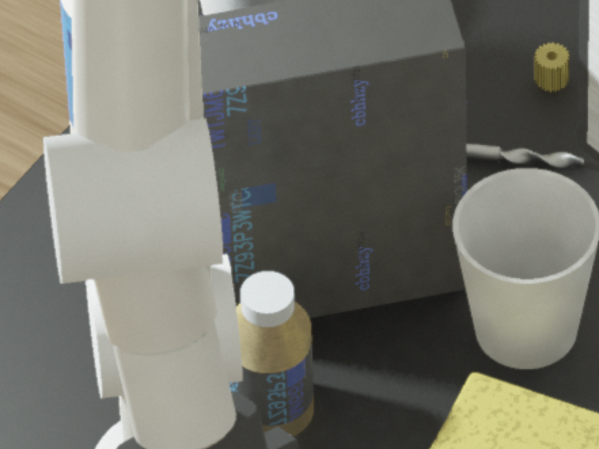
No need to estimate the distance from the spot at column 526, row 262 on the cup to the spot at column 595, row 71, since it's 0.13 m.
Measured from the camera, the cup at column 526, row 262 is 3.11 m away.
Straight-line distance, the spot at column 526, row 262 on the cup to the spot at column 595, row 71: 0.13 m.
